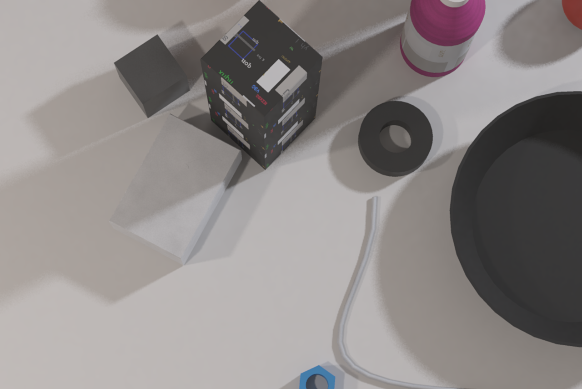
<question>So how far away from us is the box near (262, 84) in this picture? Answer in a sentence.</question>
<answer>It's 1.054 m away.</answer>
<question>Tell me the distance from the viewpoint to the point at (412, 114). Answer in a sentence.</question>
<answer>It's roughly 1.232 m from the lens.</answer>
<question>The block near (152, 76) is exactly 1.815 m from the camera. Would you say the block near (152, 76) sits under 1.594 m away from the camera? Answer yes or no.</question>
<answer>No.</answer>
